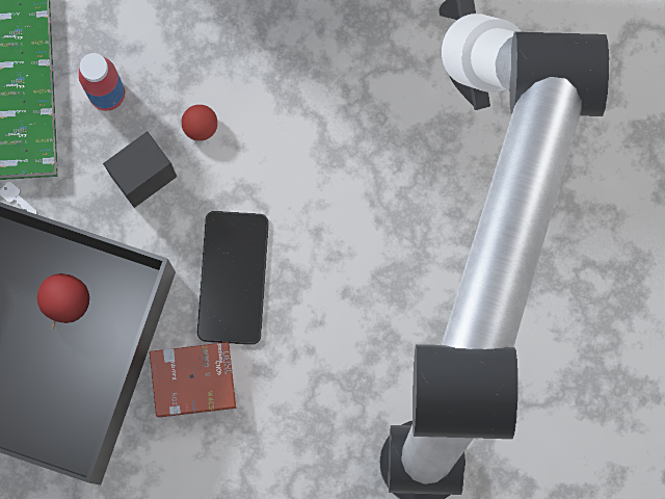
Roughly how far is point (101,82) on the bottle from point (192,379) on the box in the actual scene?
0.35 meters
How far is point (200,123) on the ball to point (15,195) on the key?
0.23 meters
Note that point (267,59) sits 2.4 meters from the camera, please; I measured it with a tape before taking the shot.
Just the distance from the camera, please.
2.4 meters
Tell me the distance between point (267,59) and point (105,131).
0.21 meters
